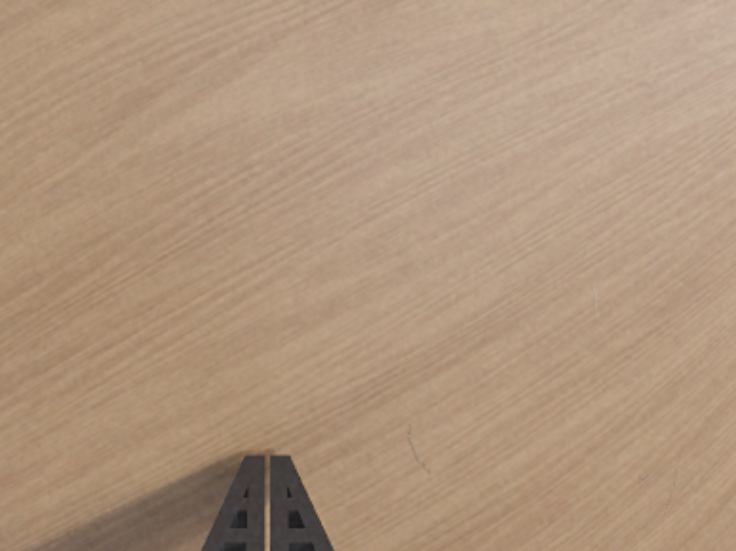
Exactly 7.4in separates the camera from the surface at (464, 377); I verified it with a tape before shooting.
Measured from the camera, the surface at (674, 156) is 8.1in away.
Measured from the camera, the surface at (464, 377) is 7.4in away.
